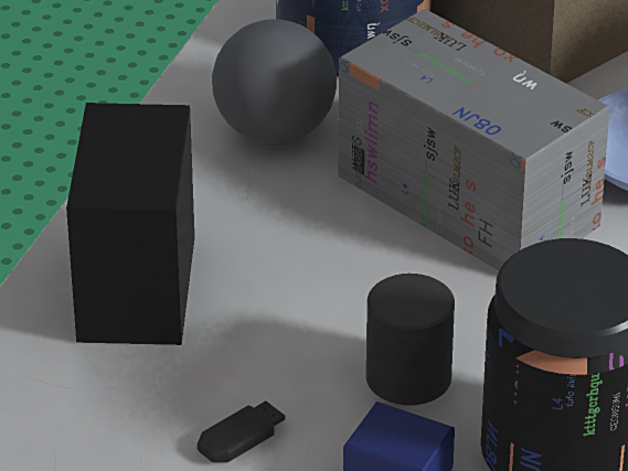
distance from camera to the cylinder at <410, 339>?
Around 124.4 centimeters.

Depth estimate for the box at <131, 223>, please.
Around 126 centimeters.

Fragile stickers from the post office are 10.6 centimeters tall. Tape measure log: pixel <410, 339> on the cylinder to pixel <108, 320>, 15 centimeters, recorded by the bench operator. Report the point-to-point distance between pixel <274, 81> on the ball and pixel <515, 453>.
Around 27.6 centimeters.

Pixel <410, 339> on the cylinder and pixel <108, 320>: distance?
15 centimeters.

